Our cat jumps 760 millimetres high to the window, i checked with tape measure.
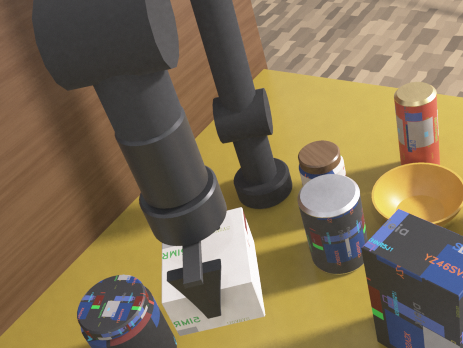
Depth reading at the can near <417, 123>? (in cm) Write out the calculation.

Real size ≈ 10.9 cm
Edges: (414, 82), (418, 162)
Size in pixels = √((418 - 414)² + (162 - 82)²) = 80 px
Focal length ≈ 610 px
Distance from the camera = focal length · real size / size in pixels = 610 · 10.9 / 80 = 83.1 cm
